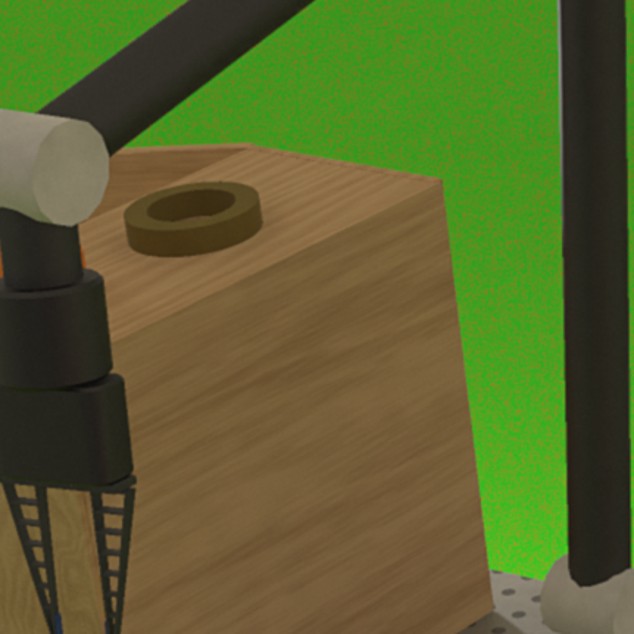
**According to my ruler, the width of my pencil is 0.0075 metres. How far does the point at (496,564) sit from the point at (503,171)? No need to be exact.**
1.8 metres

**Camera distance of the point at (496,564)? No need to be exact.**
4.2 metres

